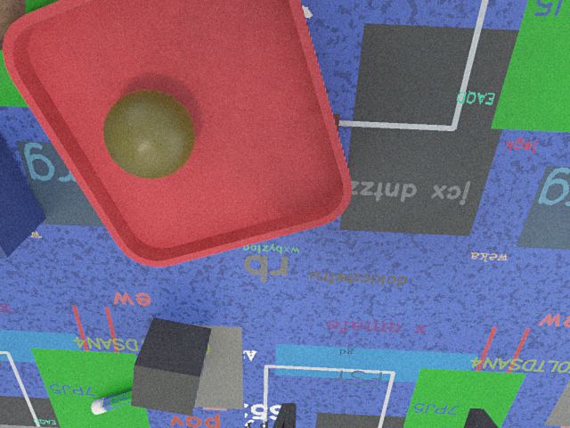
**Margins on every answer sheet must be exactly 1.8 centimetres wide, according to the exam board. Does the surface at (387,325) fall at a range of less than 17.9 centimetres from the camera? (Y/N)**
N

